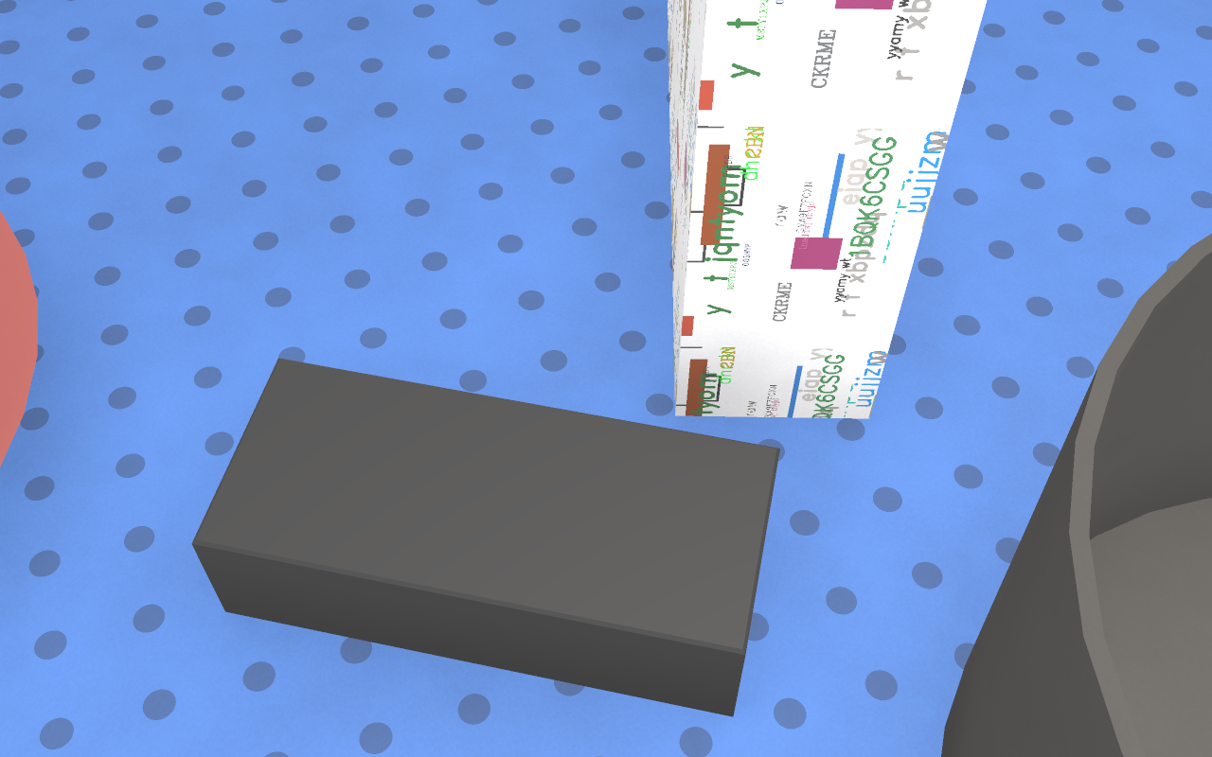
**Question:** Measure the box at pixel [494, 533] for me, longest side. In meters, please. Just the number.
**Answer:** 0.12

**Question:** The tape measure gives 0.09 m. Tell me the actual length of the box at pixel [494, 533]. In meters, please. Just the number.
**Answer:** 0.09

